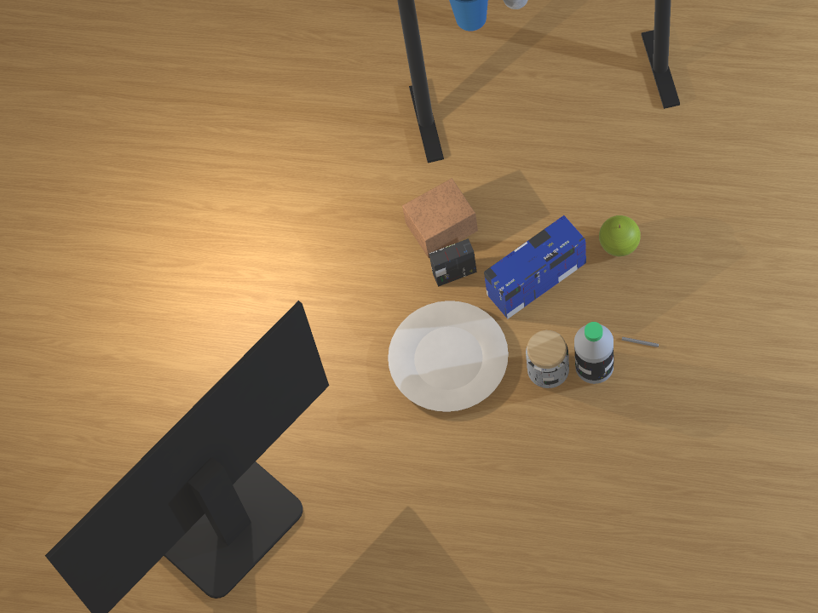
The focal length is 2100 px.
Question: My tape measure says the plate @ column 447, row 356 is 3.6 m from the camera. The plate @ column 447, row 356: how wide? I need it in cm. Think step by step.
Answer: Distance: about 360.0 cm (as stated)
Edge pixels: (407, 397), (489, 315)
Apparent size = sqrt((489 - 407)^2 + (397 - 315)^2) = 116 px
Actual size = distance * apparent size / focal length = 360.0 * 116 / 2100 = 19.9 cm
